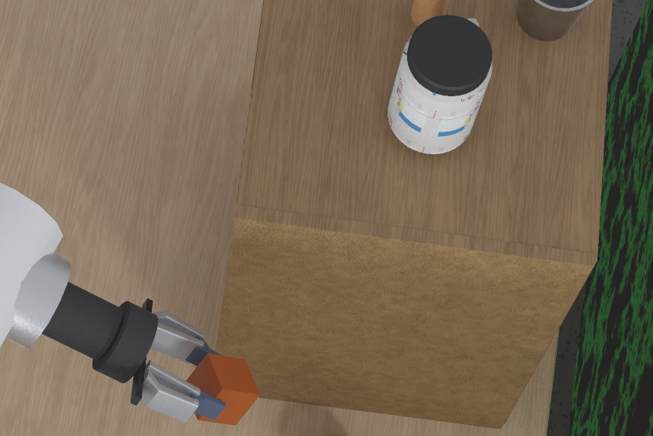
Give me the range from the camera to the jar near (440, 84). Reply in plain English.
It's roughly 1.71 metres from the lens.
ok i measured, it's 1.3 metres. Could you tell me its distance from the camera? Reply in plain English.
1.3 metres.
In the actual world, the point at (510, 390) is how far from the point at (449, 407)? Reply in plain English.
I get 0.07 metres.
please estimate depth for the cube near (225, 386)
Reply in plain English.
It's 1.36 metres away.
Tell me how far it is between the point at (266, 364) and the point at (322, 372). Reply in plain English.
I get 0.04 metres.
